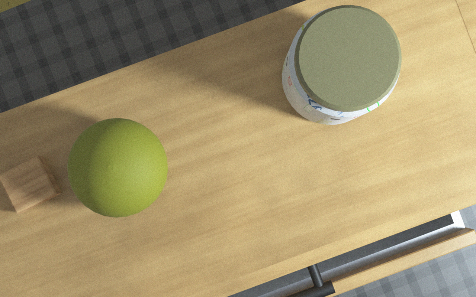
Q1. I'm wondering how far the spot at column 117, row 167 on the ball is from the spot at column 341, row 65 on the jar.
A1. 15.6 cm

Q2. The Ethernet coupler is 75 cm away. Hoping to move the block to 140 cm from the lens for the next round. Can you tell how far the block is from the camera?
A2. 61.3 cm

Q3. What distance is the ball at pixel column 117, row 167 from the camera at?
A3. 56.7 cm

